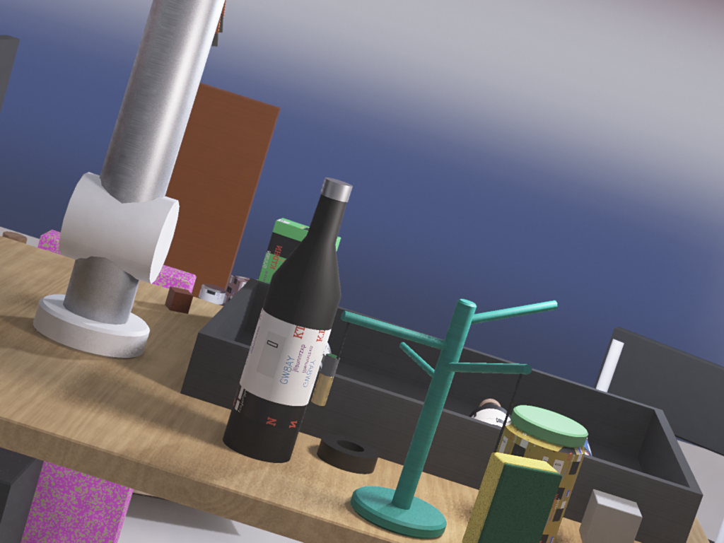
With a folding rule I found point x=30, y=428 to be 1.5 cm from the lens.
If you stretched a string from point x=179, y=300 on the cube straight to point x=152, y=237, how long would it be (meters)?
About 0.36 m
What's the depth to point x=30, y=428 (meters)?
Roughly 1.49 m. The 1.5 cm figure must have the wrong number or unit.
